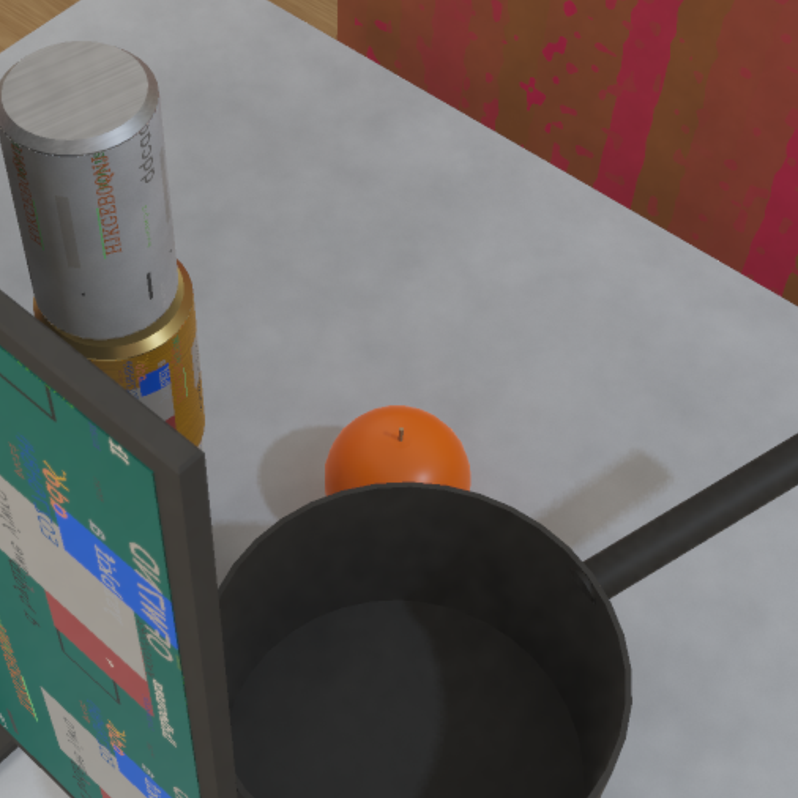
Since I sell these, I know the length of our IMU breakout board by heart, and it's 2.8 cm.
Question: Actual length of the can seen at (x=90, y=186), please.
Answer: Roughly 13 cm

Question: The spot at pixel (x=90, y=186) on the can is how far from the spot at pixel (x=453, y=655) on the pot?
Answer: Roughly 35.9 cm

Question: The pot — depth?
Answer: Roughly 81.7 cm

